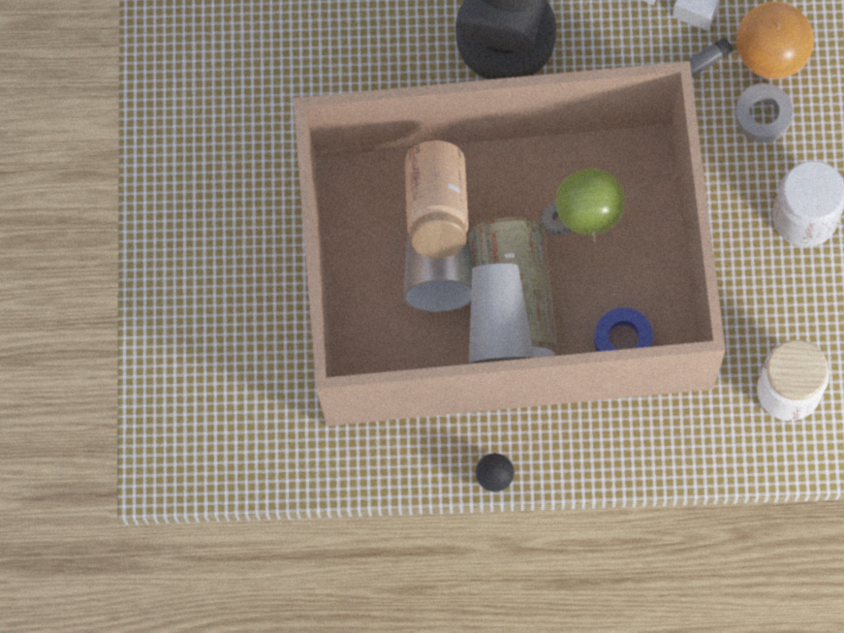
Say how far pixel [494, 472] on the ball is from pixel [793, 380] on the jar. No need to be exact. 31 cm
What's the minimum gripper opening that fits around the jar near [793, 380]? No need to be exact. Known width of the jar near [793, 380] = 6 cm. 6 cm
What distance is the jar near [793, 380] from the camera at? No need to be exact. 268 cm
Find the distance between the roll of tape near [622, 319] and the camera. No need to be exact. 278 cm
